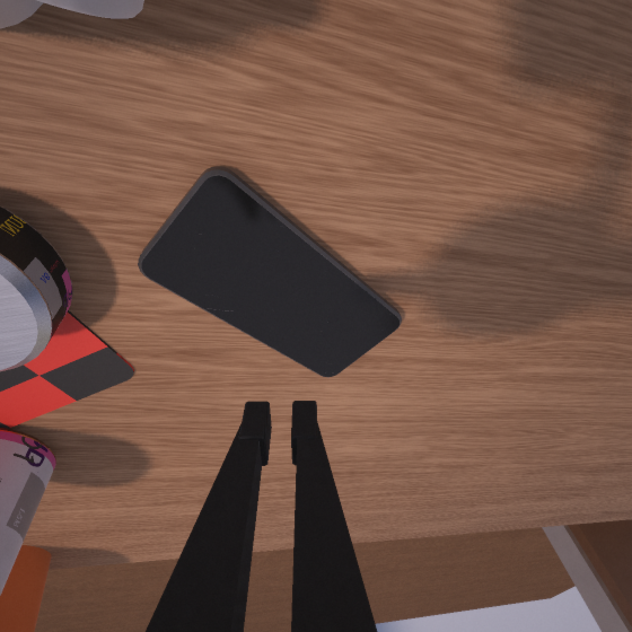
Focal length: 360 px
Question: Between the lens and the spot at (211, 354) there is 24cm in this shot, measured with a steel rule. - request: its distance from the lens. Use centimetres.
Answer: 24

